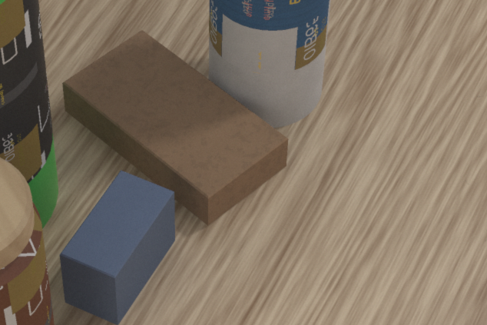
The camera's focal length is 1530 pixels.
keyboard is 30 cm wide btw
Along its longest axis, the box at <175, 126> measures 10.9 cm.
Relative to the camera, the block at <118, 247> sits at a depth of 69.3 cm.
